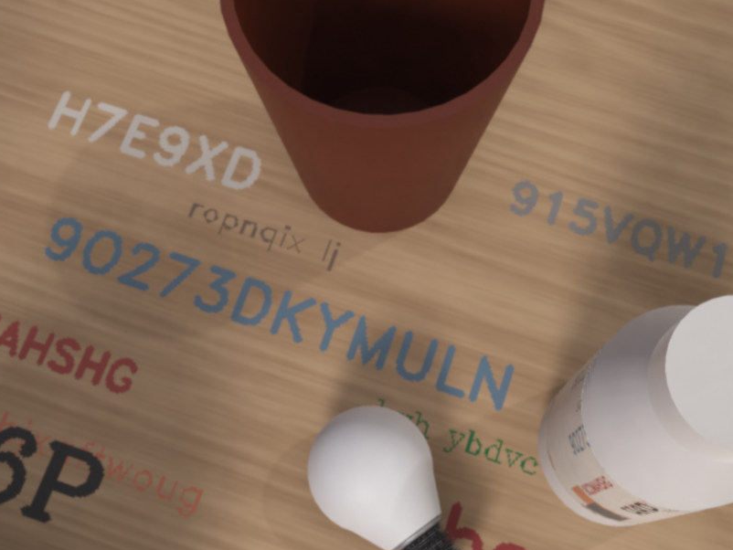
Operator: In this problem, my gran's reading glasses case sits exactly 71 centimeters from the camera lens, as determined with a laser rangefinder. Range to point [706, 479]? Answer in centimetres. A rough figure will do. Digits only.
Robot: 20
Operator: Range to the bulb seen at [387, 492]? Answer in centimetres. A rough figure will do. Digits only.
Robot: 25
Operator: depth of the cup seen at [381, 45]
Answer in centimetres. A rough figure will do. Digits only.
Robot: 30
